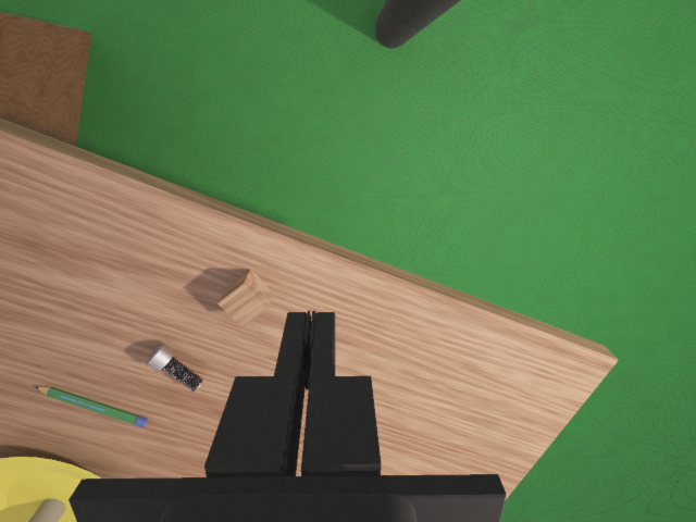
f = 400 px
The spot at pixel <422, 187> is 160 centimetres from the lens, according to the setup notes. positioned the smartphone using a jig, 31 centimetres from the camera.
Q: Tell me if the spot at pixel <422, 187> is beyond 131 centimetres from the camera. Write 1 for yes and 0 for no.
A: 1
